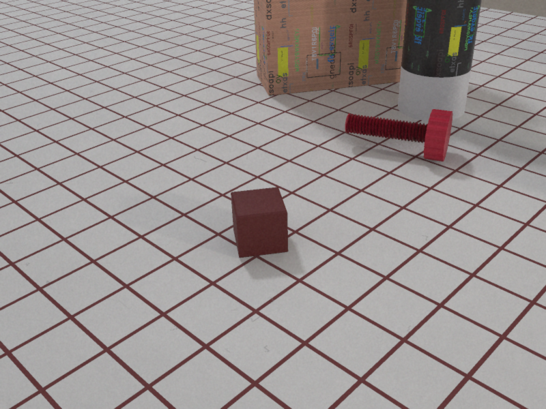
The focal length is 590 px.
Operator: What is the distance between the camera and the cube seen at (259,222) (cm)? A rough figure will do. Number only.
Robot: 34
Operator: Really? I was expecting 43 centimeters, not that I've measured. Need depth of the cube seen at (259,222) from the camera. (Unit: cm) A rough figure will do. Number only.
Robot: 34
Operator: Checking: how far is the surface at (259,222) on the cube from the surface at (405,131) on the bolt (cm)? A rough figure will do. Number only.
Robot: 17
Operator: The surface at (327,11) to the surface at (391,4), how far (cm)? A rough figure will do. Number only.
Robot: 6
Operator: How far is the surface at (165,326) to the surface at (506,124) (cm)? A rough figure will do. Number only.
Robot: 35
